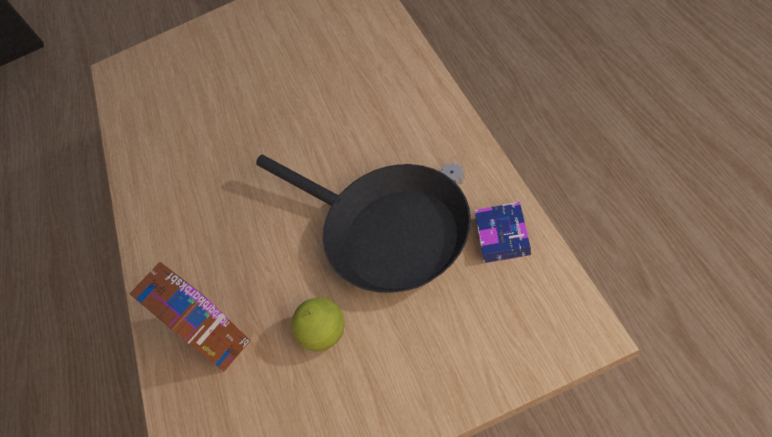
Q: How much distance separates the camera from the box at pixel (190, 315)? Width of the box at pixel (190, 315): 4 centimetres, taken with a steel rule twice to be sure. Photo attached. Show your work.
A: Physical span = 4.0 cm (from the question)
Edge pixels: (176, 332), (206, 298)
Span in the image = √((206 − 176)² + (332 − 298)²) = 45 px
Focal length ≈ 650 px
Distance from the camera = focal length × physical span / span in the image = 650 × 4.0 / 45 = 57.8 cm
